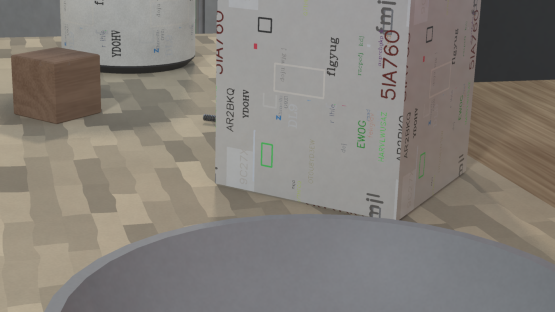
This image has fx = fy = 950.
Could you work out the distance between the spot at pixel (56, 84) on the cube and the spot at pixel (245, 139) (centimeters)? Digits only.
11.6

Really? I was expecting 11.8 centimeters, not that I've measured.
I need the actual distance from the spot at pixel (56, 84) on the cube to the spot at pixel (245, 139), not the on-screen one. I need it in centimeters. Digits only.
11.6

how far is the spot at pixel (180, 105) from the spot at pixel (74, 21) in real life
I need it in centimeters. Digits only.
10

